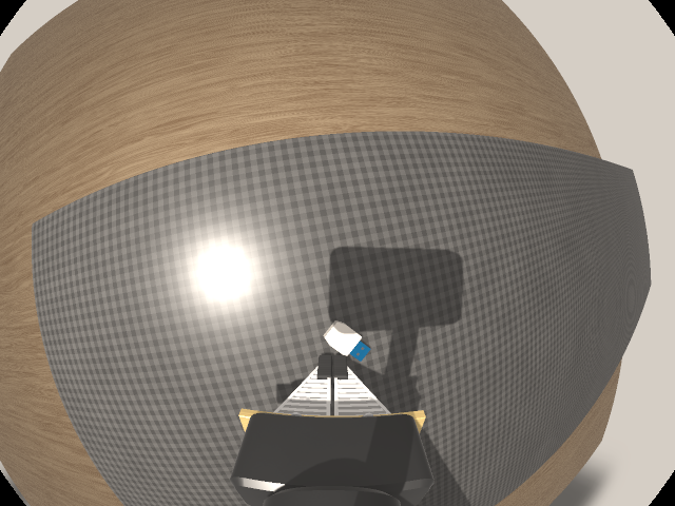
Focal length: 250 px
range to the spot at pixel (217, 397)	14.9 centimeters
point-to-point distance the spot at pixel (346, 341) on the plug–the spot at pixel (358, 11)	223 centimeters
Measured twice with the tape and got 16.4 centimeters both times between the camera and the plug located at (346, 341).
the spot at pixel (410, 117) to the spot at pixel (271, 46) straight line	93.6 centimeters
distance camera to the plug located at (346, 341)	16.4 centimeters
